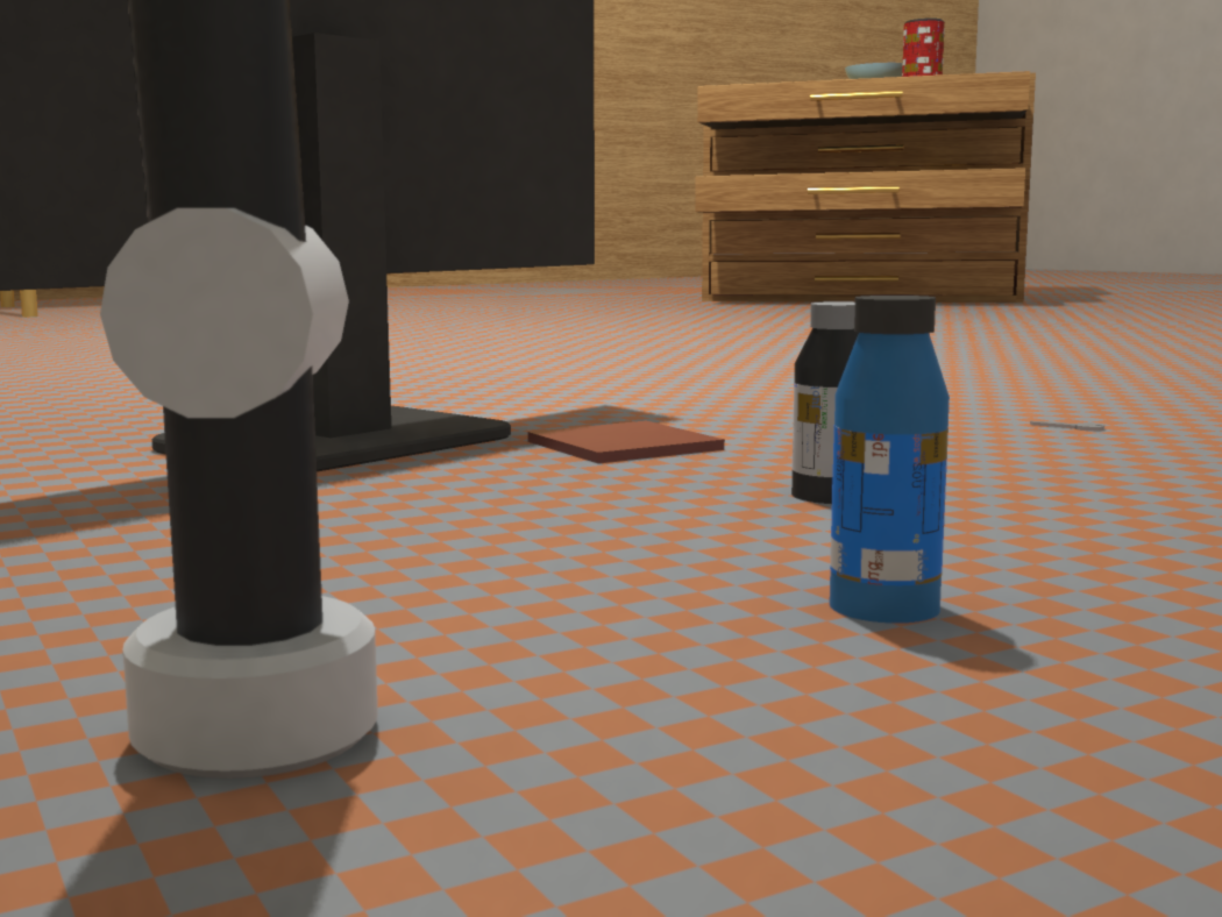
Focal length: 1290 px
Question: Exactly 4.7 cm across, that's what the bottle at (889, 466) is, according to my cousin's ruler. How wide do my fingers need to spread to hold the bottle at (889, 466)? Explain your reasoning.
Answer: True span ≈ 4.7 cm (as stated)
No estimate is needed, so the answer is 4.7 cm.
